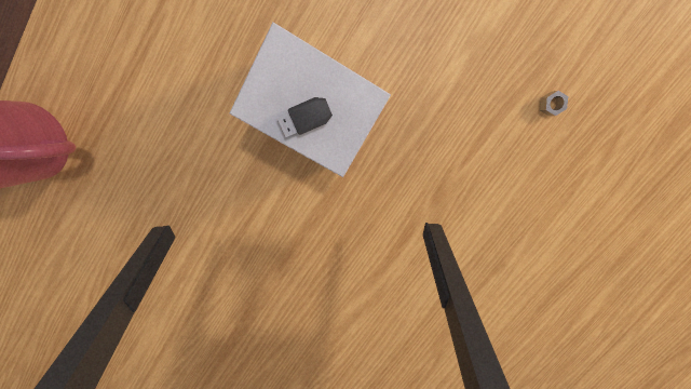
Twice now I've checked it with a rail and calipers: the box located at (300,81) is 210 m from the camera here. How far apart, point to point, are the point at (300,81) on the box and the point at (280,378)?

approximately 329 millimeters

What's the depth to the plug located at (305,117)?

approximately 206 millimeters

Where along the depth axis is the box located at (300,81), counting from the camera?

That 210 m doesn't fit this picture. I'd estimate 210 millimeters.

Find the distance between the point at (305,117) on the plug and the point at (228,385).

approximately 332 millimeters

